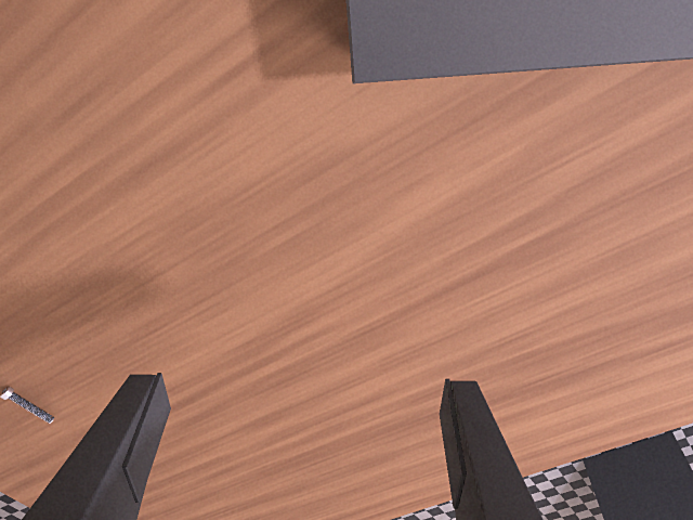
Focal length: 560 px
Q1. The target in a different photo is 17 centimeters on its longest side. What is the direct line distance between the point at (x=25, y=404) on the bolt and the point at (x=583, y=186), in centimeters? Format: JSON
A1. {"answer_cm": 27}

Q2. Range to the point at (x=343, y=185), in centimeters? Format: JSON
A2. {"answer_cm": 20}

